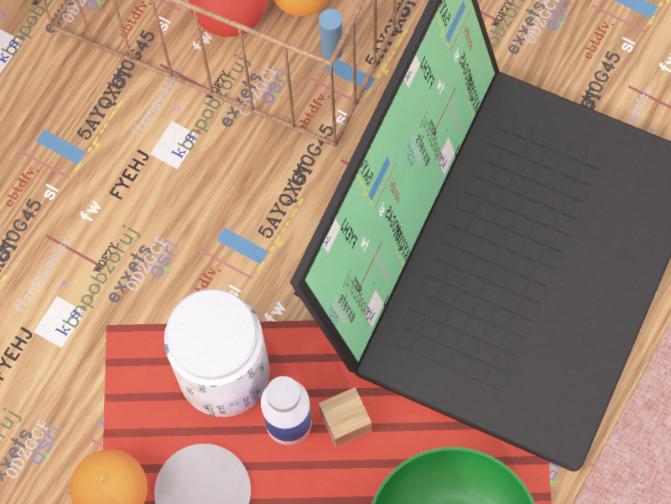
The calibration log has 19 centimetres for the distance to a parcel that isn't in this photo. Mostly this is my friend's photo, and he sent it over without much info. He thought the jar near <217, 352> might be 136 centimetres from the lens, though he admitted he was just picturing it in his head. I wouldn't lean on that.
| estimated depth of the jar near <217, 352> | 149 centimetres |
